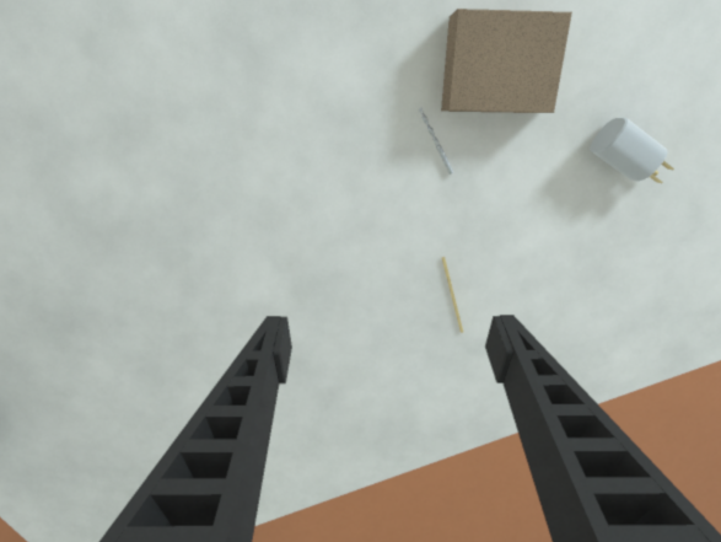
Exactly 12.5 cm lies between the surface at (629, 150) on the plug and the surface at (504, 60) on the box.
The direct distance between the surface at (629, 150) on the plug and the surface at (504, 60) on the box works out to 12.5 cm.
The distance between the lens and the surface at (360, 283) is 39 cm.
